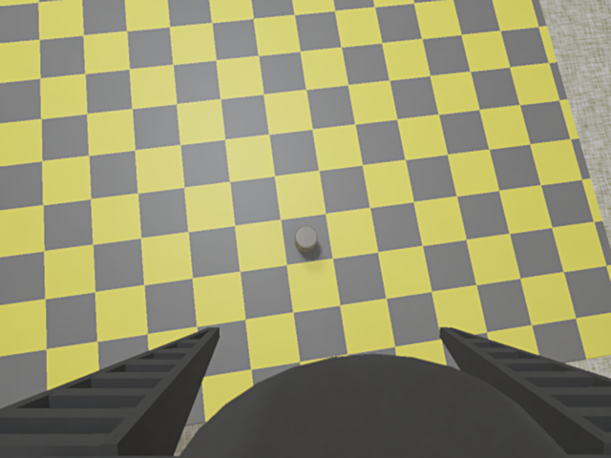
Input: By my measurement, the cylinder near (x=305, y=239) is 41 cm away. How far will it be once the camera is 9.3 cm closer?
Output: 31.7 cm
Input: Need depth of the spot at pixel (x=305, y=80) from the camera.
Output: Roughly 48.7 cm
